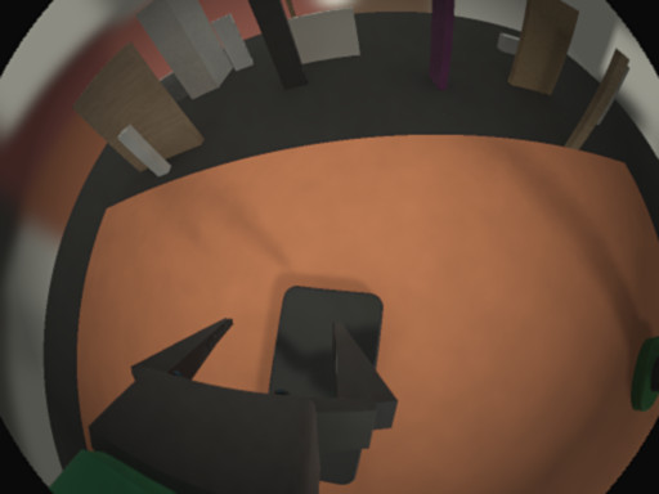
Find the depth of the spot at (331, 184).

19.9 centimetres

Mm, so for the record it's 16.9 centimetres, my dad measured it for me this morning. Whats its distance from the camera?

16.9 centimetres

